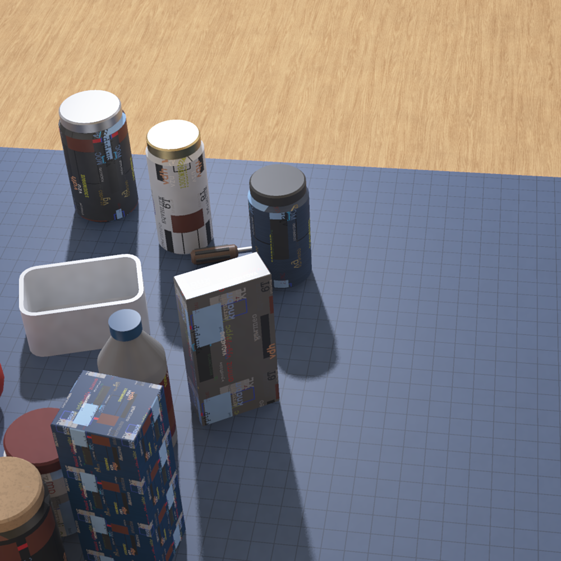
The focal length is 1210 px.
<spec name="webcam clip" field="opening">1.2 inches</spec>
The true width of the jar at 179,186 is 2.6 inches.
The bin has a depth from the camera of 53.5 inches.
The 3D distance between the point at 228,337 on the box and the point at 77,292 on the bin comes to 10.7 inches.
